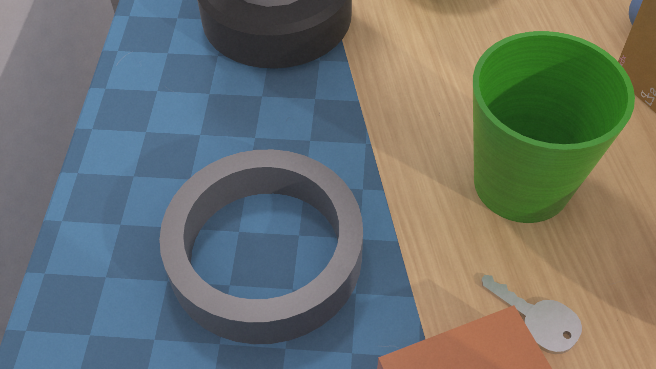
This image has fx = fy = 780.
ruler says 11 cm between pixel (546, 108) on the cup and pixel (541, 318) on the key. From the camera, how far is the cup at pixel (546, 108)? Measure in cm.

41 cm

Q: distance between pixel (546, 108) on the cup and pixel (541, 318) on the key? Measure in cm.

11 cm

